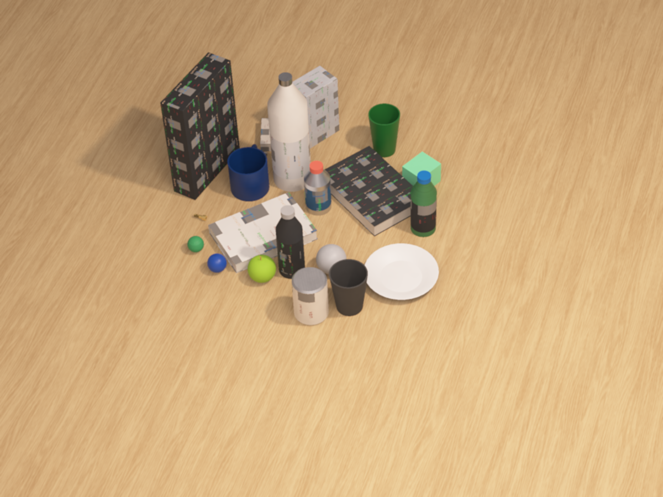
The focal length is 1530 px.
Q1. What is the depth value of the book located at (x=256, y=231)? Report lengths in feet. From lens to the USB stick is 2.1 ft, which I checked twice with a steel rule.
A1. 11.1 ft.

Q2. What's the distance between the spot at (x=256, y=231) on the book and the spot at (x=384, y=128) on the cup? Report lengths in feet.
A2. 1.3 ft.

